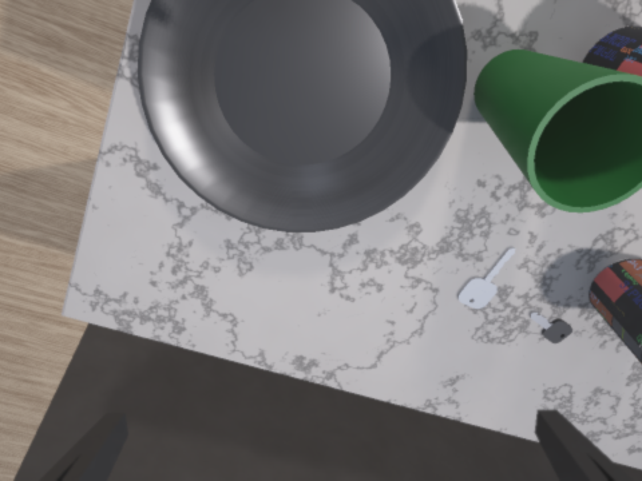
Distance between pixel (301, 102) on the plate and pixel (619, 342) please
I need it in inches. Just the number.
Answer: 14
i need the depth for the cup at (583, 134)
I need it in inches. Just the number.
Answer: 12
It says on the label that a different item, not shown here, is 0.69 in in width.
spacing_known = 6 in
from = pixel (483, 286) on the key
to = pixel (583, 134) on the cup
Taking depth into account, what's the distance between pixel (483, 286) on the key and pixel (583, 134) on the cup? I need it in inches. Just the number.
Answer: 6
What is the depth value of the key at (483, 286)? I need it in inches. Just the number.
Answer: 16
